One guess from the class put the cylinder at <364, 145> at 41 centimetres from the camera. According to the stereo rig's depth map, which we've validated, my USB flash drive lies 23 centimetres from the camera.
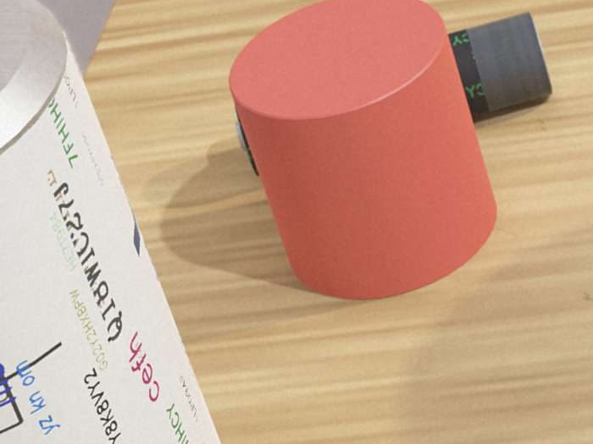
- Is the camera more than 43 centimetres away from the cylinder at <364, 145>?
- Yes
